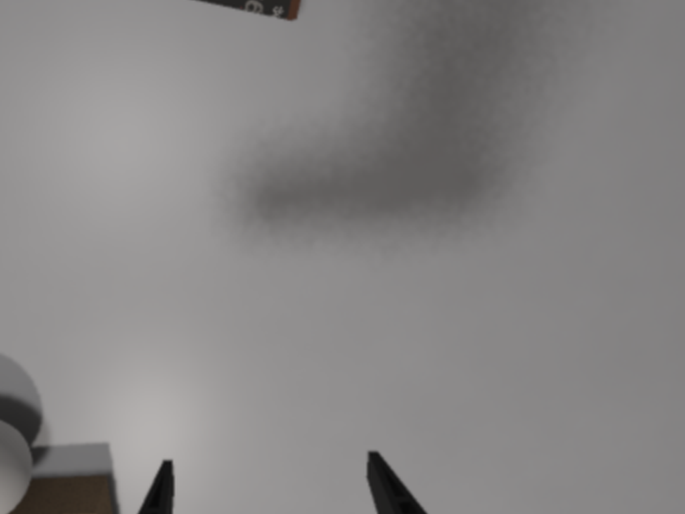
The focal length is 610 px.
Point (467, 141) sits 315 mm from the camera.
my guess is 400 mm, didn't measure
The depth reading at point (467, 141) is 315 mm.
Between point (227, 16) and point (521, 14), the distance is 134 mm.
